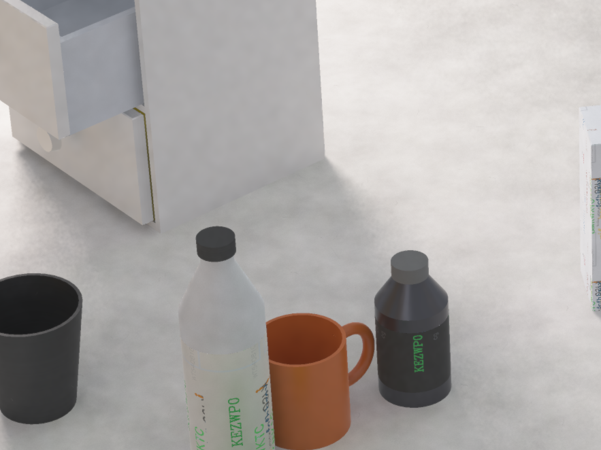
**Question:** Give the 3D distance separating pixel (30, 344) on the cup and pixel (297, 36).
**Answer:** approximately 0.45 m

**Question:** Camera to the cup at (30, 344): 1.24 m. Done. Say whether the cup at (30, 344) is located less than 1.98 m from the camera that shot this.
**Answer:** yes

